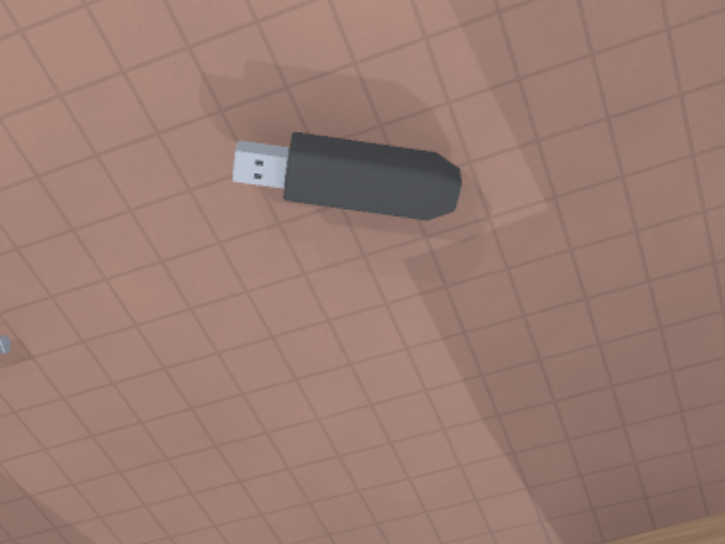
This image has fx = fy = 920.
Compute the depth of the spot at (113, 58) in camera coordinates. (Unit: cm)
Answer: 20.2 cm
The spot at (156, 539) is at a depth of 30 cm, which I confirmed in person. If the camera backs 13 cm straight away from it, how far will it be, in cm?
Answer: 43 cm
